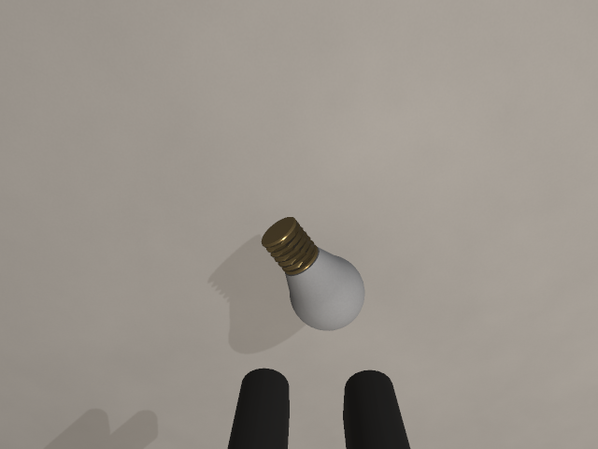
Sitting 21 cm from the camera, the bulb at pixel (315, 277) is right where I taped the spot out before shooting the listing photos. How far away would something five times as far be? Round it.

105 cm

